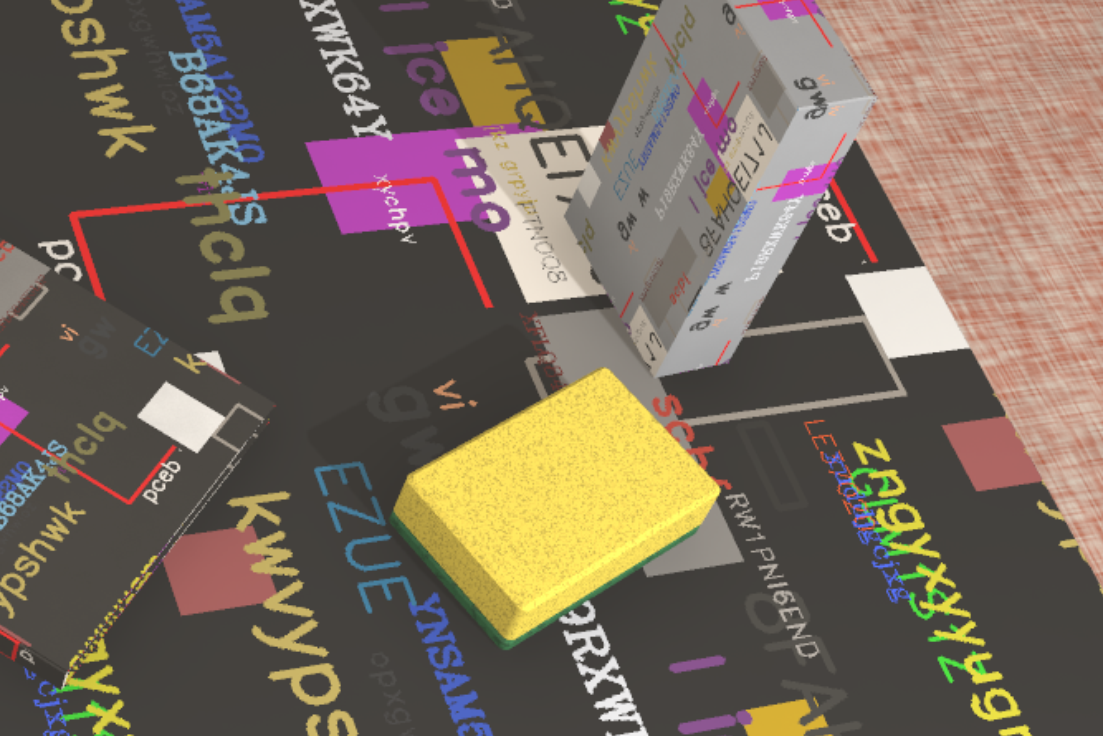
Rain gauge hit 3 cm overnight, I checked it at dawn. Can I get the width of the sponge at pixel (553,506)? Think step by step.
Distance from the camera ≈ 104.8 cm
Endpoints: (503, 422), (606, 587)
Span in pixels = √((606 - 503)² + (587 - 422)²) = 195 px
Focal length ≈ 2710 px
Real span = distance from the camera × span in pixels / focal length = 104.8 × 195 / 2710 = 7.5 cm
